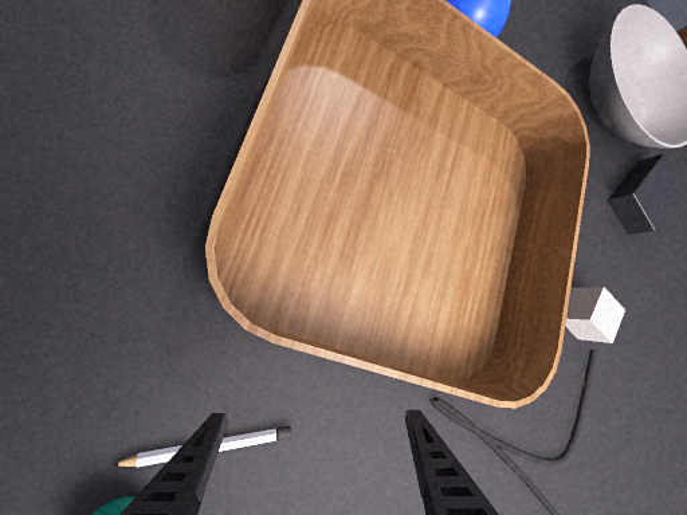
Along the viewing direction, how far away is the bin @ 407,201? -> 278 millimetres.
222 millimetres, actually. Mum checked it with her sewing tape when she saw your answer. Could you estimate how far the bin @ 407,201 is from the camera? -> 222 millimetres.
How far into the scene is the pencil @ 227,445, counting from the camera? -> 164 millimetres.
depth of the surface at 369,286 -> 205 millimetres.
